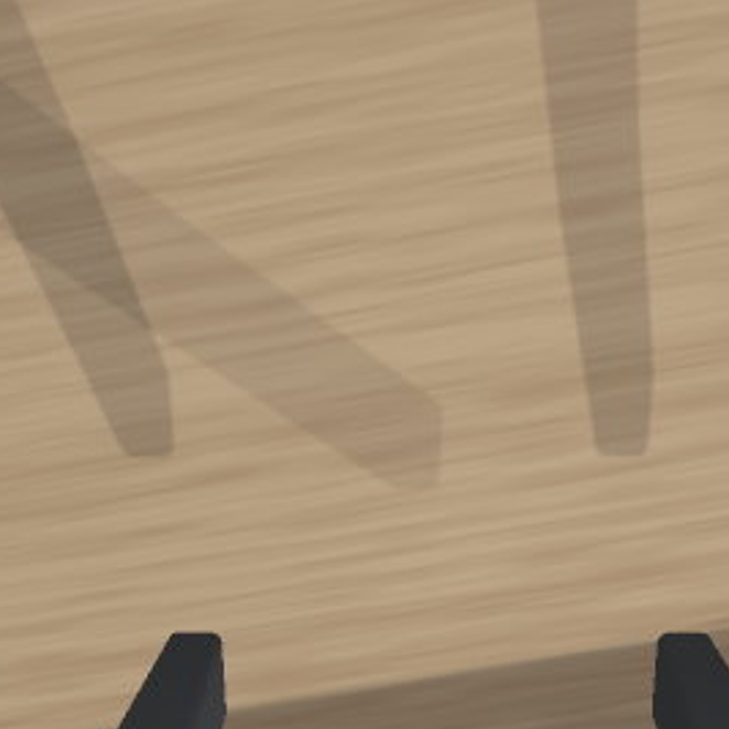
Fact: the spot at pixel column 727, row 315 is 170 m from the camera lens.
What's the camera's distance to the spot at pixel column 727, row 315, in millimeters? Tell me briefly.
Roughly 167 millimeters. The 170 m figure must have the wrong number or unit.

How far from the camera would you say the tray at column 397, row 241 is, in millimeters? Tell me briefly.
166 millimeters.

